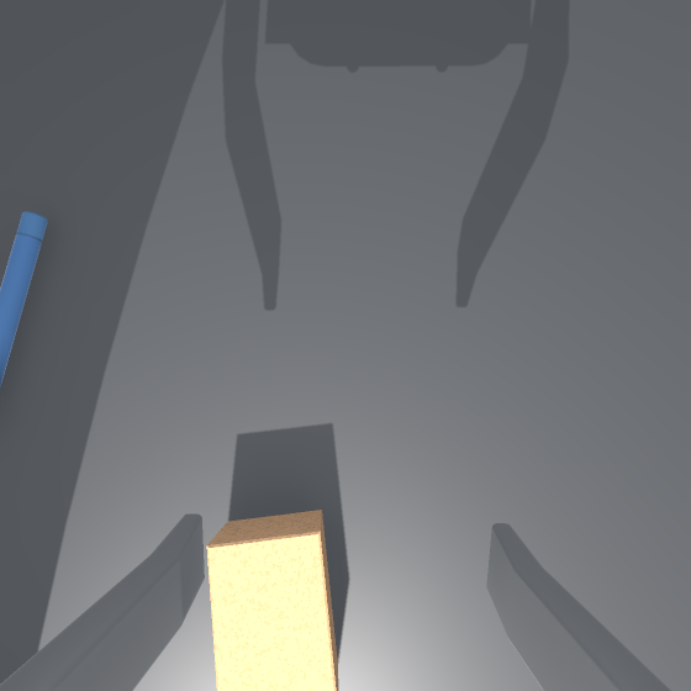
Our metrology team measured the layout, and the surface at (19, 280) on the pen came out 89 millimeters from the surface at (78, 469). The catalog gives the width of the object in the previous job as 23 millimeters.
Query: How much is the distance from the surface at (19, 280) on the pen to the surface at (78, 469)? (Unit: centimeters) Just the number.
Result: 8.9
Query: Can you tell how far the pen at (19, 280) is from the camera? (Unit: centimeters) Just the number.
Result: 19.8
